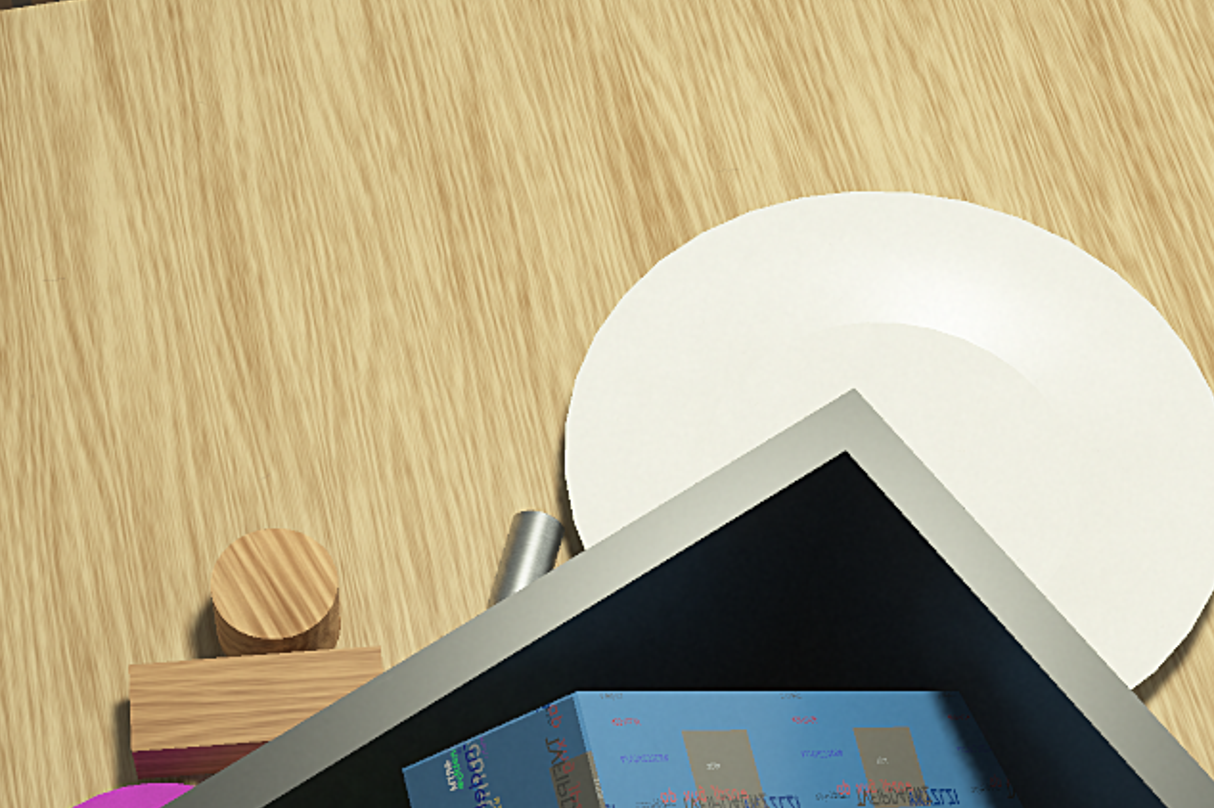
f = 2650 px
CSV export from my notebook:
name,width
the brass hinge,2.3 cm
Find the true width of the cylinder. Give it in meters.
0.041 meters
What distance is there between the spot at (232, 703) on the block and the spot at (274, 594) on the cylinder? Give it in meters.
0.039 meters
